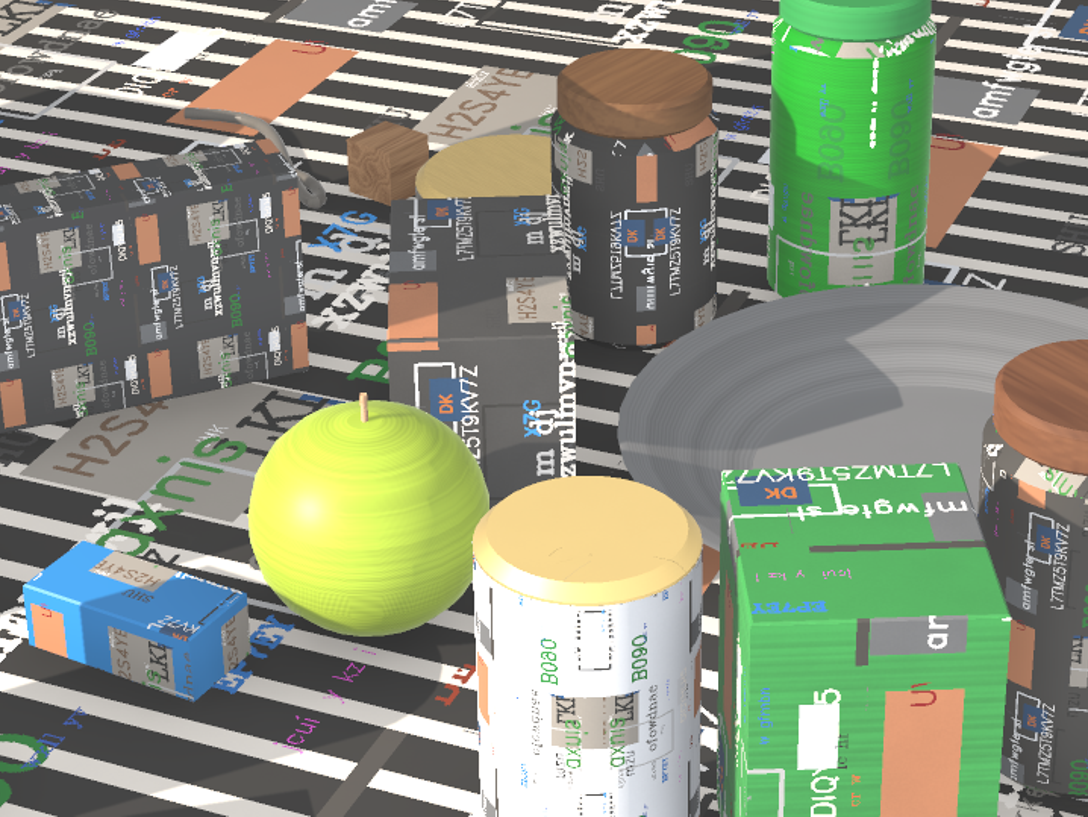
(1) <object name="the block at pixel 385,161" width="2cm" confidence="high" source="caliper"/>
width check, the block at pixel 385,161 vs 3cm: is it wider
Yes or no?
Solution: no
